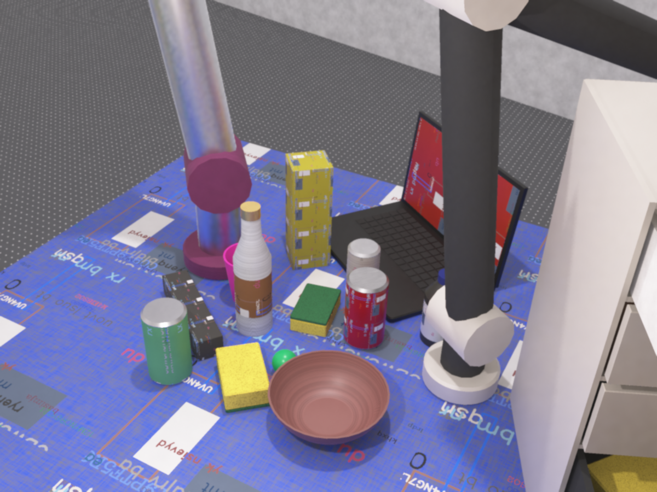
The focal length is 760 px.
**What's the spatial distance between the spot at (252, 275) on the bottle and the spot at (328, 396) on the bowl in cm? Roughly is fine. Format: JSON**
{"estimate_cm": 22}

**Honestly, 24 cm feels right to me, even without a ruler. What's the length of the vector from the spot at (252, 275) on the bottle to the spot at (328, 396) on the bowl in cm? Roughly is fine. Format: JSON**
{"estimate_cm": 22}

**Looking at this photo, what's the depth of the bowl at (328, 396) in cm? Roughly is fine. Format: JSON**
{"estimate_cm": 112}

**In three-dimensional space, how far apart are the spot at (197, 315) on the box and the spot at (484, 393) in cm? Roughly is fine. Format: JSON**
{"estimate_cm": 46}

